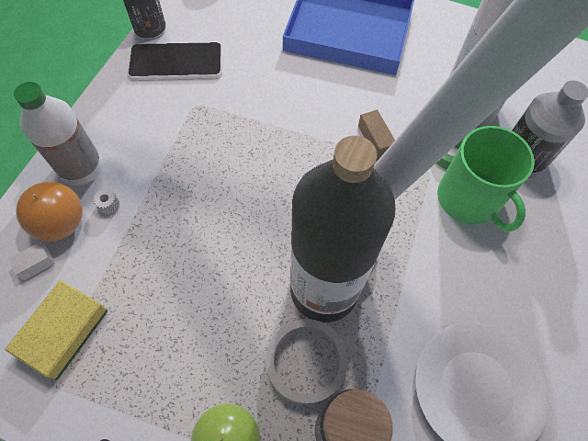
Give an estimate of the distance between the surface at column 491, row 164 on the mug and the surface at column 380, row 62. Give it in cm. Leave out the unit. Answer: 23.6
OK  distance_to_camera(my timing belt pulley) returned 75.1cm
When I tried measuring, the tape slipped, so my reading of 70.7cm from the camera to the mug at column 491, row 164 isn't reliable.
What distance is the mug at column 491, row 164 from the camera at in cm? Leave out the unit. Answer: 67.3
